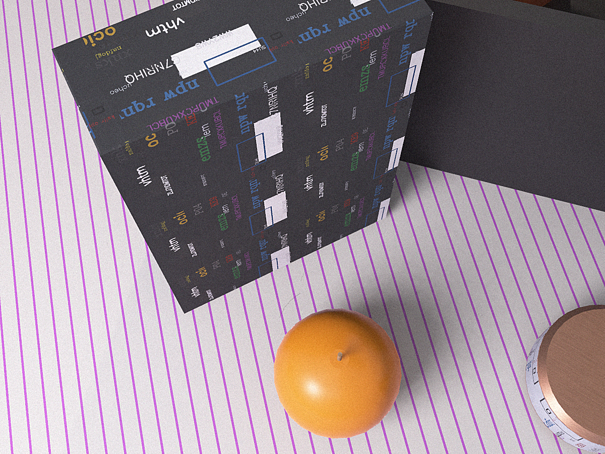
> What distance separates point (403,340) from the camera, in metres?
around 0.485 meters
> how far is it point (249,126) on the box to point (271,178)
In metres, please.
around 0.058 meters
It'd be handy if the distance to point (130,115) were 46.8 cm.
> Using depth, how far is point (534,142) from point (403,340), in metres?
around 0.15 meters
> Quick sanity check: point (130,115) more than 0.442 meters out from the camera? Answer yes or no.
no
